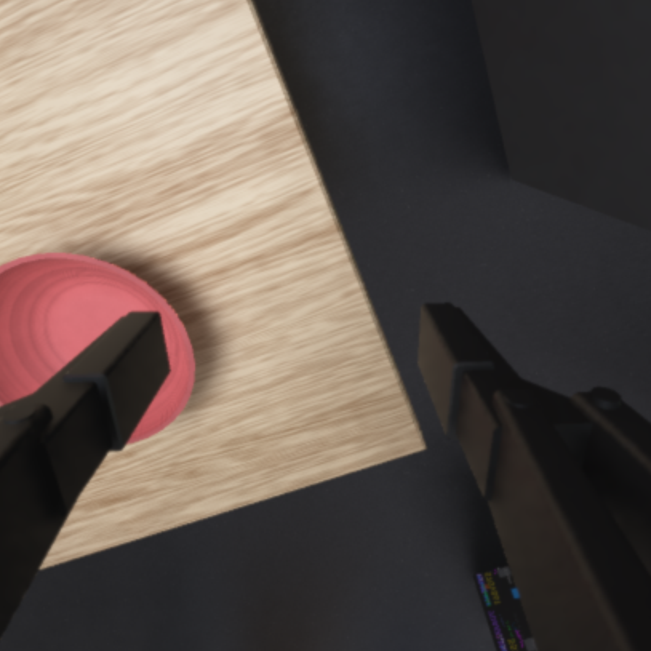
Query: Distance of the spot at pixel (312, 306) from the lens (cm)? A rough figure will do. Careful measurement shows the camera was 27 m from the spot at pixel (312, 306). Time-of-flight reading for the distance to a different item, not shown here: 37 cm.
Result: About 27 cm, going by the photo. Is 27 m a typo?
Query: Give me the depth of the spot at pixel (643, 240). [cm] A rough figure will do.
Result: 89 cm
